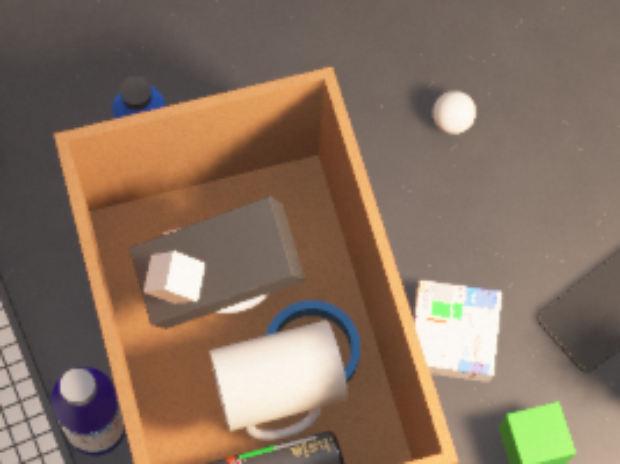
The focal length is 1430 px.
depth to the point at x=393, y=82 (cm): 151
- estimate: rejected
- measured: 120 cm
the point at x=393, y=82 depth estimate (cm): 120
